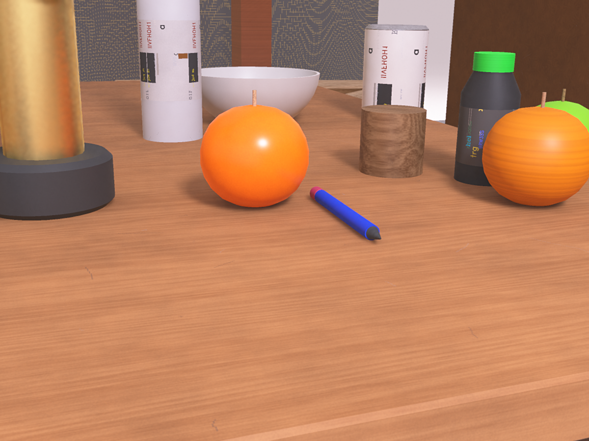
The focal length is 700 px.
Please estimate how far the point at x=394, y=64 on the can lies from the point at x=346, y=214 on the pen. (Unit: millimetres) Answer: 409 mm.
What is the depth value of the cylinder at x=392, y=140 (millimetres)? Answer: 544 mm.
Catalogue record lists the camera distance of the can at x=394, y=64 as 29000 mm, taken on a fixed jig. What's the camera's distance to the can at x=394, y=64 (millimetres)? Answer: Roughly 790 mm. The 29000 mm figure must have the wrong number or unit.
